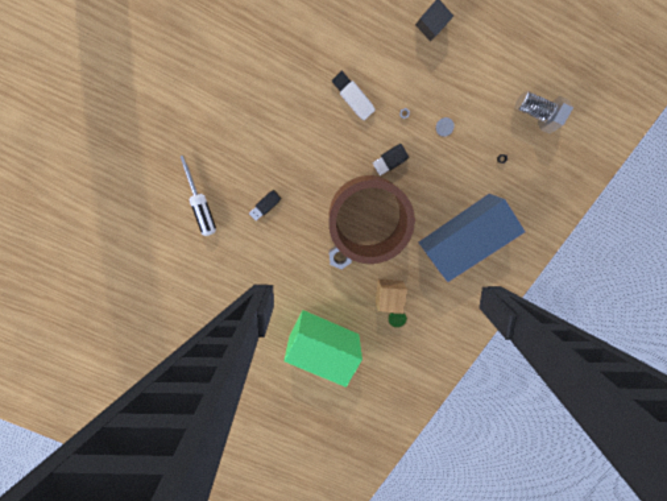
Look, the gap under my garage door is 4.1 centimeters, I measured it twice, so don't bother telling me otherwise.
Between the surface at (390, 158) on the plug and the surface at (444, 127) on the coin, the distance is 6.9 centimeters.
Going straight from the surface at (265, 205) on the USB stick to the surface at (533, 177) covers 30.8 centimeters.
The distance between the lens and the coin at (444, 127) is 41.1 centimeters.
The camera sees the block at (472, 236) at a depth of 40.6 centimeters.
